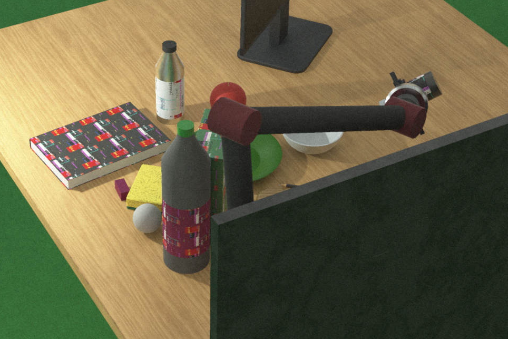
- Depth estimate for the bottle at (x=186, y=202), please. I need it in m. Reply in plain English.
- Approximately 2.2 metres.
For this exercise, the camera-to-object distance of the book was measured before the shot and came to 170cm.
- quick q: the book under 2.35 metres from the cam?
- yes
